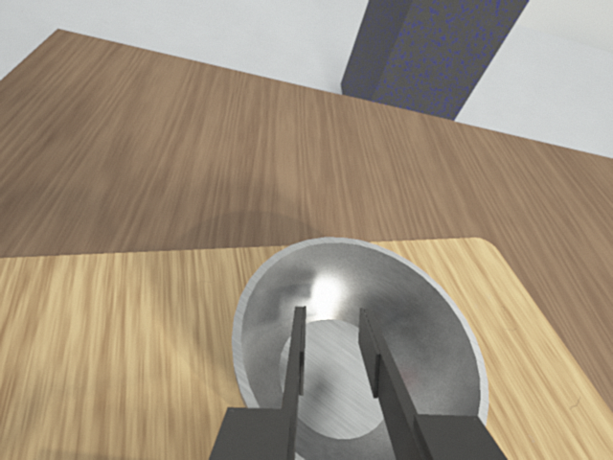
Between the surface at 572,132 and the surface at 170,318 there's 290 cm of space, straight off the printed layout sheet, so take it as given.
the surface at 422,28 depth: 123.5 cm
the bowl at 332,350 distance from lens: 16.3 cm
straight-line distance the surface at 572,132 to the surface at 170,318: 290 cm
